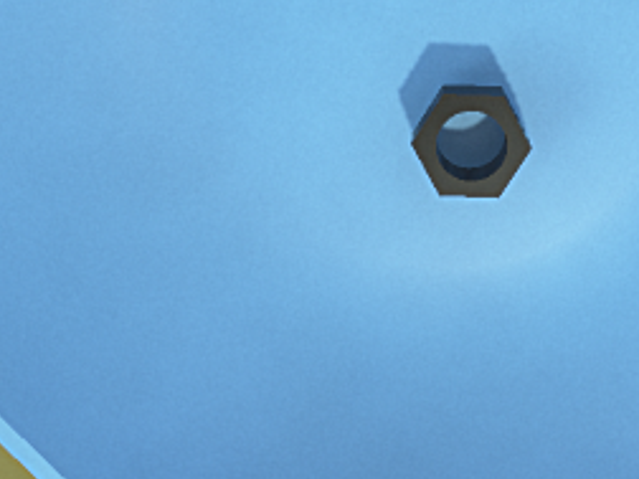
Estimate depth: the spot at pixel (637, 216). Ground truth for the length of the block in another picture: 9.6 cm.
19.6 cm

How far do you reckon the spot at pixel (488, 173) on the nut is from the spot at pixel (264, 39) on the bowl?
4.1 cm

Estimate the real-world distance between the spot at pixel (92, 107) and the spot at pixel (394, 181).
4.9 cm

